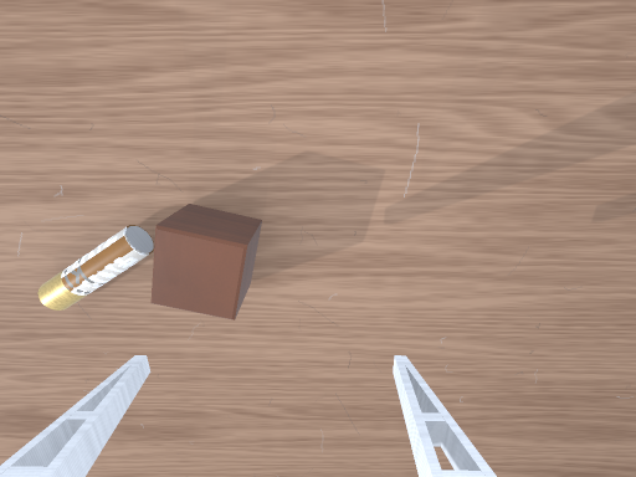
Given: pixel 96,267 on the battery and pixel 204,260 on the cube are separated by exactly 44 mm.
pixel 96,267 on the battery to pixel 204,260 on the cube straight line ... 44 mm.
